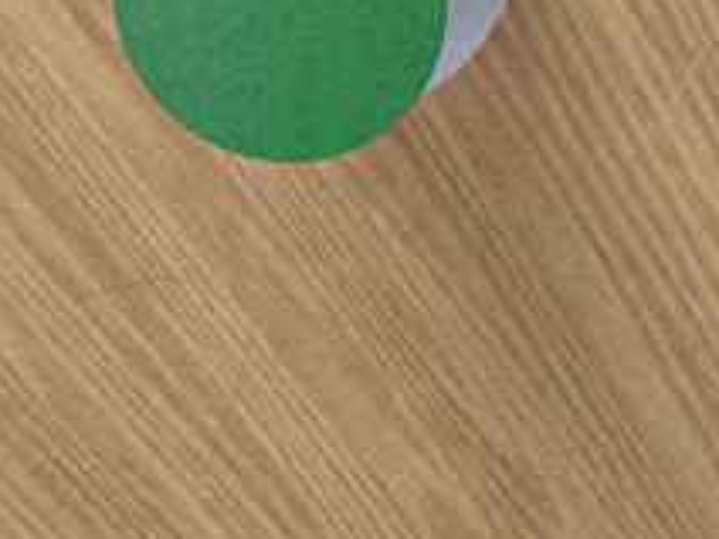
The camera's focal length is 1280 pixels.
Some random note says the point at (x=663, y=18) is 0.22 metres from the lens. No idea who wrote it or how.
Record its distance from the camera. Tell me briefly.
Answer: I'd estimate 0.248 metres.
